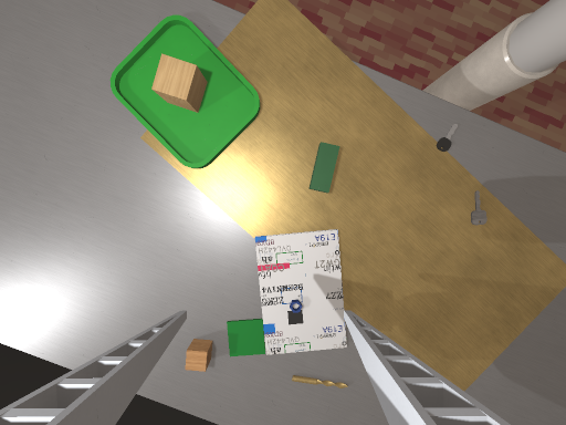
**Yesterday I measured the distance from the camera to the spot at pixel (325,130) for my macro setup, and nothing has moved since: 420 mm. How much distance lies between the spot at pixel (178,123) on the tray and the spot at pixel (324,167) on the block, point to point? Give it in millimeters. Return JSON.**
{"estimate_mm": 257}

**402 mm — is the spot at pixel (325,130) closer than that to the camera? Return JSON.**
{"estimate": false}

